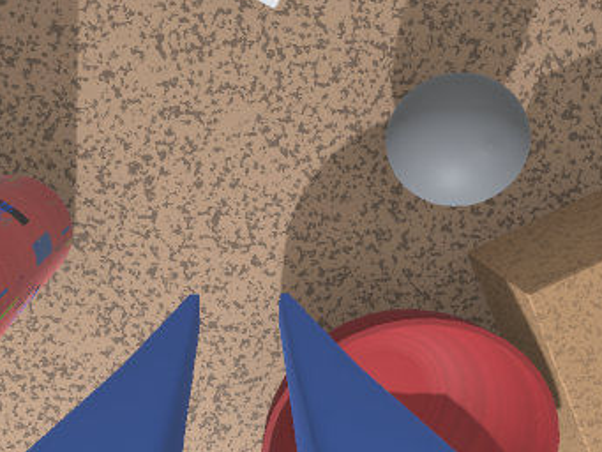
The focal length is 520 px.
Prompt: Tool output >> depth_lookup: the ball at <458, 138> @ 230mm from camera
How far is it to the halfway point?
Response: 115mm

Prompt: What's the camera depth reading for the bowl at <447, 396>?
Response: 333mm

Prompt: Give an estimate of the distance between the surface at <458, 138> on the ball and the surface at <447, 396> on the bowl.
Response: 175mm

